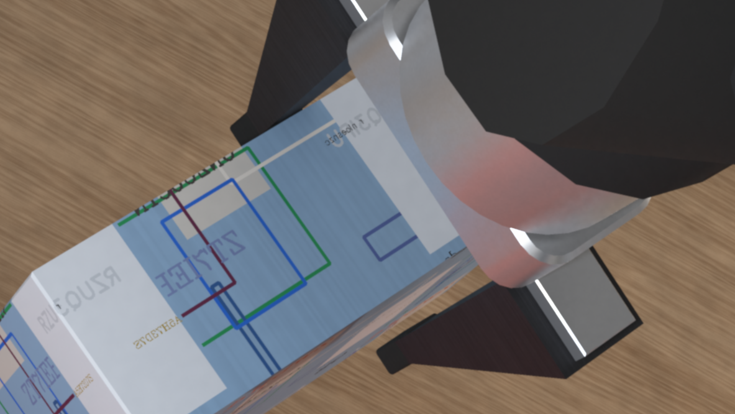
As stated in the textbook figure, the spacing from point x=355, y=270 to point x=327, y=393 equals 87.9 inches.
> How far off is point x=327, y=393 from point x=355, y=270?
87.9 inches
